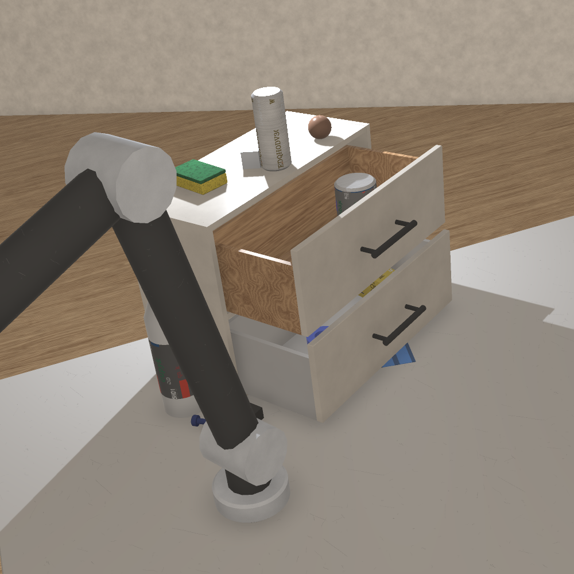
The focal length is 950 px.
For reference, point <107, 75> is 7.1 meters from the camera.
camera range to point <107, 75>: 7.1 meters
